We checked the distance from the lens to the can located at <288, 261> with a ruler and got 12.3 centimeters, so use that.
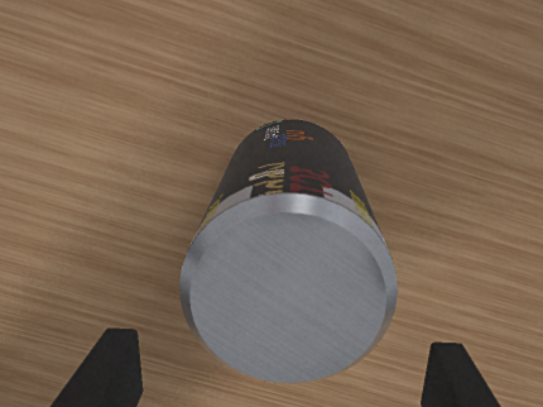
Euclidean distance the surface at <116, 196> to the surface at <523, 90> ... 19.4 centimeters
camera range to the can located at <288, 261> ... 12.3 centimeters
